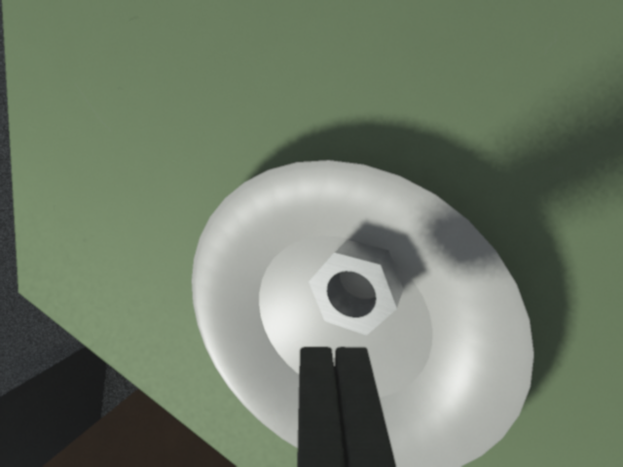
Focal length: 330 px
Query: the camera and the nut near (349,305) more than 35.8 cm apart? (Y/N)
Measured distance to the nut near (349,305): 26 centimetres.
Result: N
